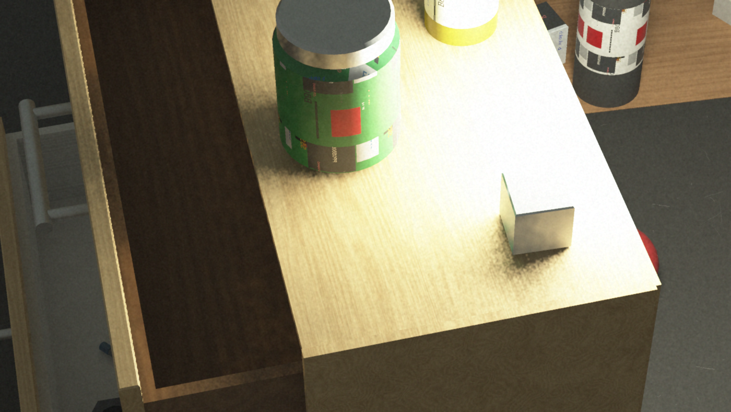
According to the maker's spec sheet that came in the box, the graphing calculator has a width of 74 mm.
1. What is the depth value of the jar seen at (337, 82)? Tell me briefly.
982 mm, roughly.
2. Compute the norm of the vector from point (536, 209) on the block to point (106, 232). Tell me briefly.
It comes to 253 mm.
